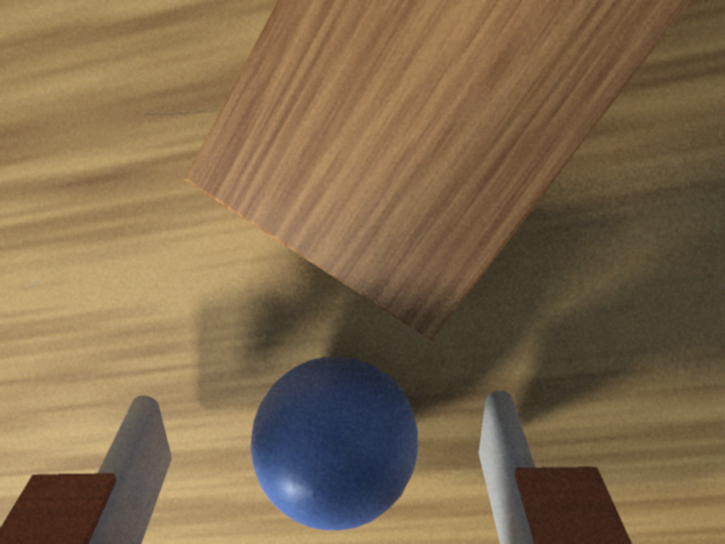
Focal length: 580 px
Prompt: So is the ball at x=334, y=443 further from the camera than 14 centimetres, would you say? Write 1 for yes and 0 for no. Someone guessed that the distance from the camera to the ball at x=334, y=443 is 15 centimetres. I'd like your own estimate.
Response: 0

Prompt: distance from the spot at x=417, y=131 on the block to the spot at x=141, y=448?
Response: approximately 9 centimetres

